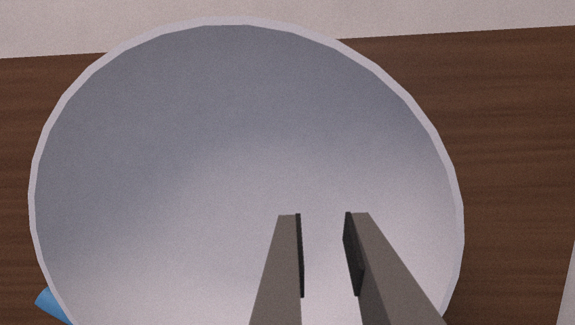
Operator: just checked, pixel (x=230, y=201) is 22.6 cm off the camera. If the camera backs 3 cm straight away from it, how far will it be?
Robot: That comes to 25.6 cm.
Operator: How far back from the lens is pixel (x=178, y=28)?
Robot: That's 15.1 cm.
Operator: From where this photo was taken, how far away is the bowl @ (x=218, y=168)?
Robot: 22 cm.
